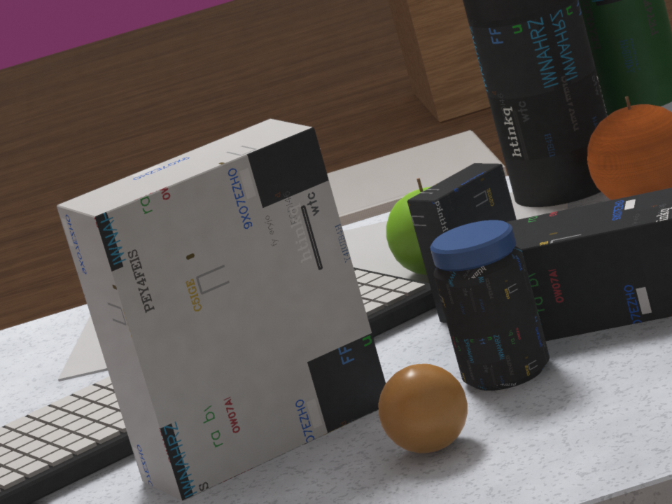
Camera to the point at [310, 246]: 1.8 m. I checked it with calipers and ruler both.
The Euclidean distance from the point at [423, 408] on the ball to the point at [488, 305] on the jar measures 0.11 m.
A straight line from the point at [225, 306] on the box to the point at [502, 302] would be 0.18 m long.
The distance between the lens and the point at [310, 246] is 1.8 m.
